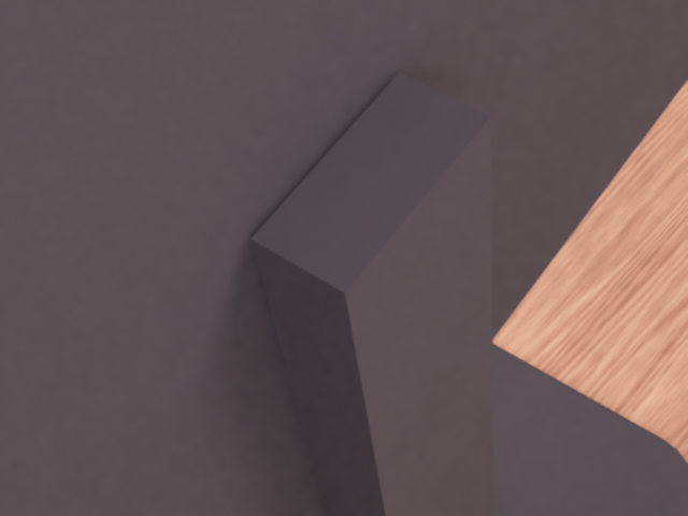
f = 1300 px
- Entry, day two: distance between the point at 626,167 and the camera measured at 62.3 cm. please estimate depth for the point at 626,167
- 62.3 cm
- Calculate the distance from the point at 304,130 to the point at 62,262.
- 7.1 cm
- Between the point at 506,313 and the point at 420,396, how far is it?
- 13.3 cm
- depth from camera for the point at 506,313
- 46.6 cm
